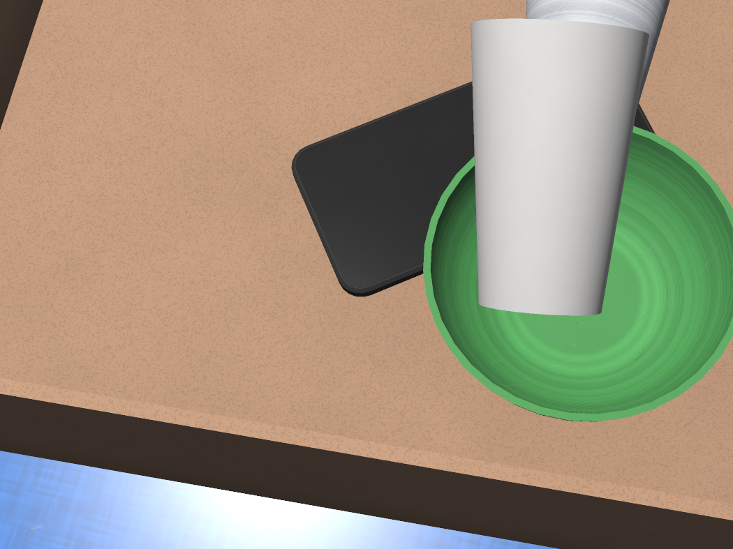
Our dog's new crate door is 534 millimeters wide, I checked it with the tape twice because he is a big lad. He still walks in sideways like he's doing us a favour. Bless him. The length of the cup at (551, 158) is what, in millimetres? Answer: 109
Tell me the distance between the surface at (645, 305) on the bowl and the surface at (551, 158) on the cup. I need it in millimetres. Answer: 111
